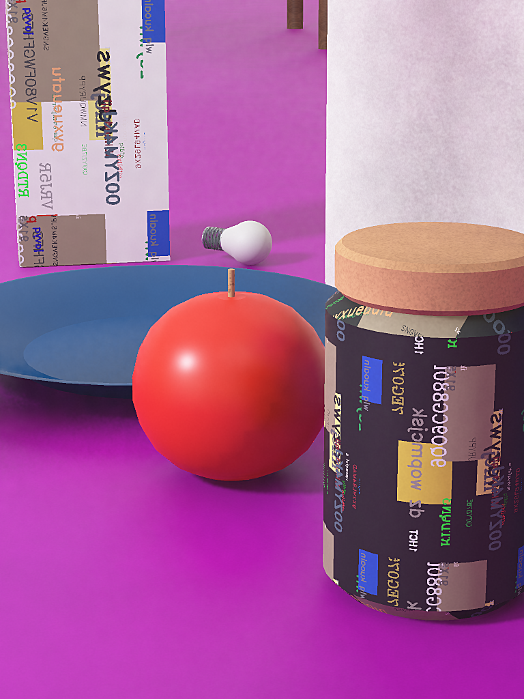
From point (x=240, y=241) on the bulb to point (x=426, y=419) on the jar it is 464 millimeters.
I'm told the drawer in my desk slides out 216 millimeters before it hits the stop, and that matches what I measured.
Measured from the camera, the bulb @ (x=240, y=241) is 878 millimeters away.
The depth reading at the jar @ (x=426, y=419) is 426 millimeters.
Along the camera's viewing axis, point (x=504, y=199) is 708 millimeters out.
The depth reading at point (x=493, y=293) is 420 millimeters.
